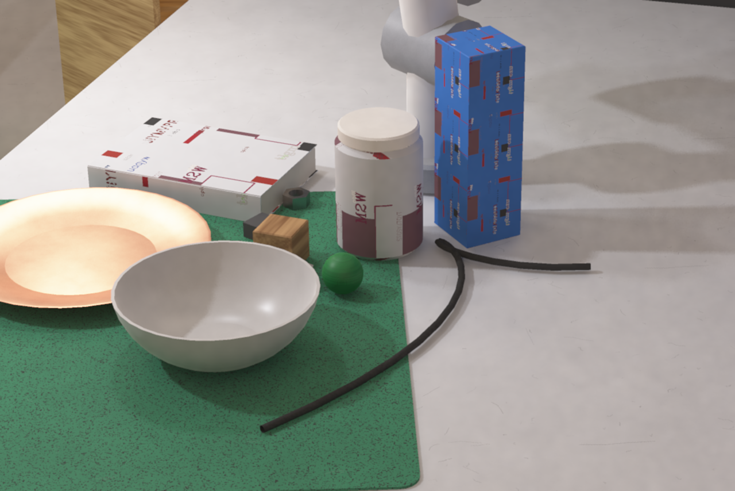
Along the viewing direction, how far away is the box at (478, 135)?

approx. 1.75 metres

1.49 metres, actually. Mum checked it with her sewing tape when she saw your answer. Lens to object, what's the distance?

1.49 metres

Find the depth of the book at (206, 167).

approx. 1.62 metres

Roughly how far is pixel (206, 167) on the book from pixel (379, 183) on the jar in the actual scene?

approx. 0.21 metres

